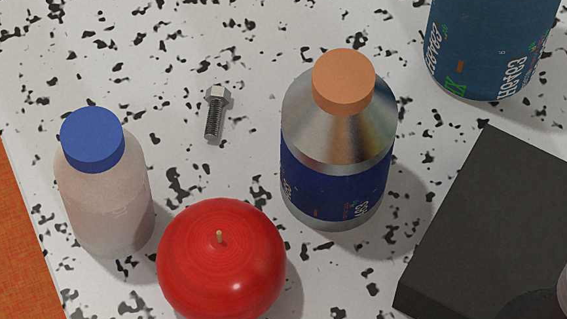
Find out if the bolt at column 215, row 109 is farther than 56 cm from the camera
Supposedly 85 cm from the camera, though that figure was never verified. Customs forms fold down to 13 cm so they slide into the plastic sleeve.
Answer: Yes.
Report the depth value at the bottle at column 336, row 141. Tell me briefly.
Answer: 64 cm, roughly.
